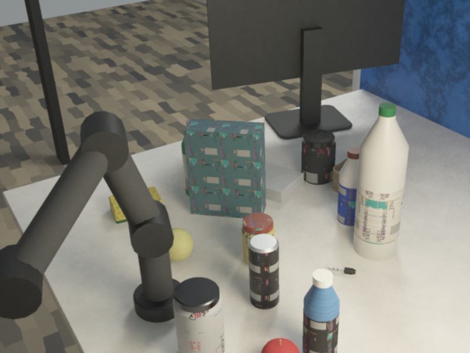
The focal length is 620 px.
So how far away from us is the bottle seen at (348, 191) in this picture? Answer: Roughly 125 centimeters.
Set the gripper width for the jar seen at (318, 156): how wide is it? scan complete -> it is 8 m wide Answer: 8 m can't be right. It looks like about 8 centimeters.
